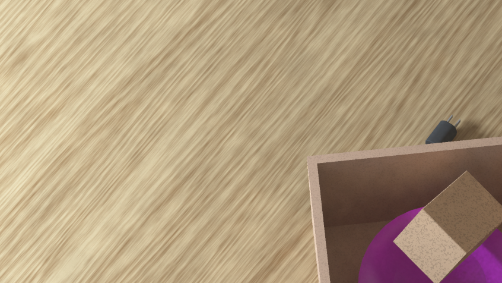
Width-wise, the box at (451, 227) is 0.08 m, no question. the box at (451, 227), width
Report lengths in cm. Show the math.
Real size ≈ 8.0 cm (as stated)
So the width is 8.0 cm.
